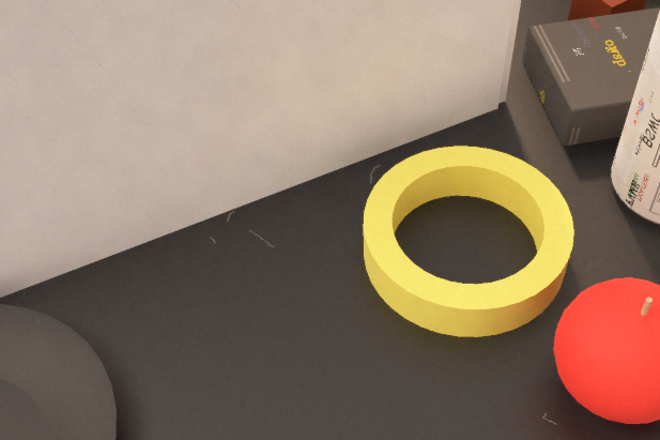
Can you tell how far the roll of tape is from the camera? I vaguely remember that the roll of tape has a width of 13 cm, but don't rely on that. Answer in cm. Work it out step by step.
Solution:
Real size ≈ 10.2 cm
Endpoints: (364, 241), (572, 241)
Size in the image = 572 - 364 = 208 px
Focal length ≈ 890 px
Distance = focal length * real size / size in the image = 890 * 10.2 / 208 = 43.6 cm
